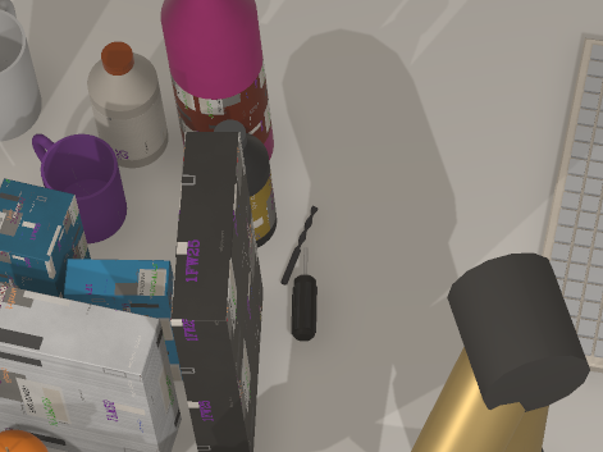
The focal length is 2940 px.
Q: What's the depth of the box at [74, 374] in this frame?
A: Approx. 2.57 meters
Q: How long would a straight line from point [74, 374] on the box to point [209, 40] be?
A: Approx. 0.33 meters
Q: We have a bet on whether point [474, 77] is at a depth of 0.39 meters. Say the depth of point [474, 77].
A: Approx. 2.9 meters
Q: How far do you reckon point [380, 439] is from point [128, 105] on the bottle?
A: Approx. 0.4 meters
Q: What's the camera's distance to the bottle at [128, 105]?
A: Approx. 2.78 meters
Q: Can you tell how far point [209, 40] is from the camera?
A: Approx. 2.65 meters
